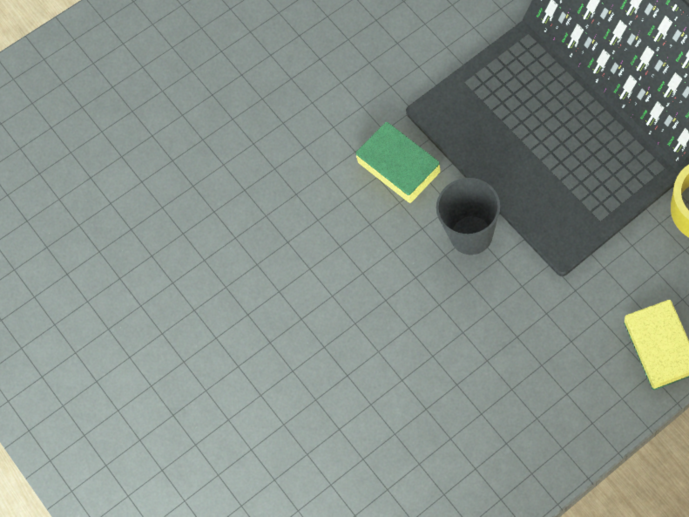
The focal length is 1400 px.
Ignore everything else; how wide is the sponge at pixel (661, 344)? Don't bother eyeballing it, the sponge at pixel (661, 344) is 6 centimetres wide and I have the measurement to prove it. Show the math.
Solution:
Real size = 6.0 cm (your figure)
So the width is 6.0 cm.
